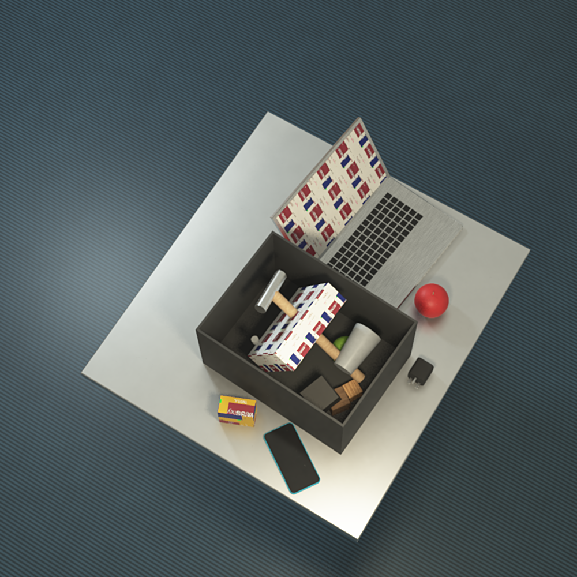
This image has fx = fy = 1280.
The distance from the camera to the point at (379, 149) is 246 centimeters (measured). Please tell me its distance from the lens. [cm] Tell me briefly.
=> The camera is 246 centimeters from the point at (379, 149).
